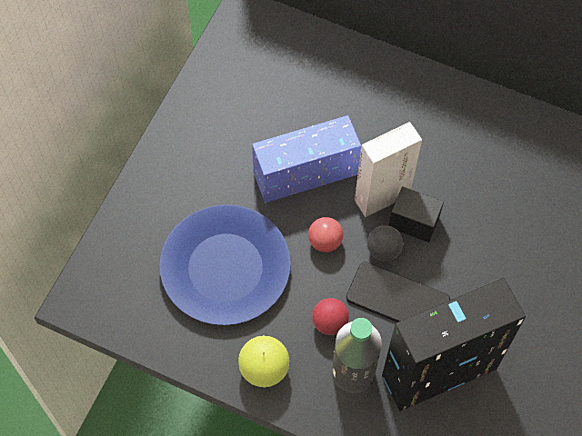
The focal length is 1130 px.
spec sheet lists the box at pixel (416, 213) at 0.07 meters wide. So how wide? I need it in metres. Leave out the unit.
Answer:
0.07
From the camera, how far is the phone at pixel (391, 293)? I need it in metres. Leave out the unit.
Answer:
1.75
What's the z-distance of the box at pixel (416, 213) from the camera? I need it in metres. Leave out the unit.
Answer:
1.75
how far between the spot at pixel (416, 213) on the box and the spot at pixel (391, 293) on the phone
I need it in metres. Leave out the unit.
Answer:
0.13
